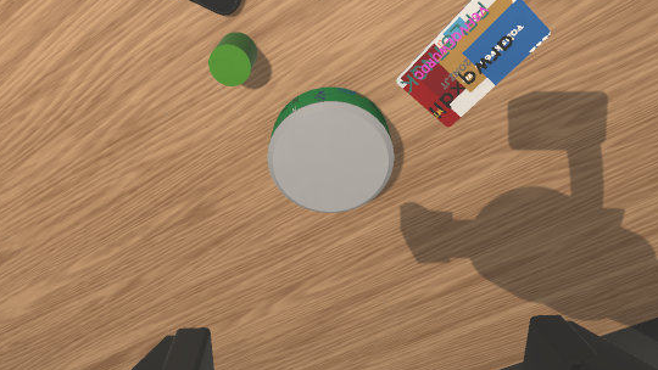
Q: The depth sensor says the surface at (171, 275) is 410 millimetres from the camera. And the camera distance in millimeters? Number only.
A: 410
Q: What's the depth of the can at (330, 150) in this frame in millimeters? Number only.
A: 303
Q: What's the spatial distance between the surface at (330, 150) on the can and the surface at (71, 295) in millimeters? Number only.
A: 301
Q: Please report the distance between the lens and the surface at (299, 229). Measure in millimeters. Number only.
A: 382
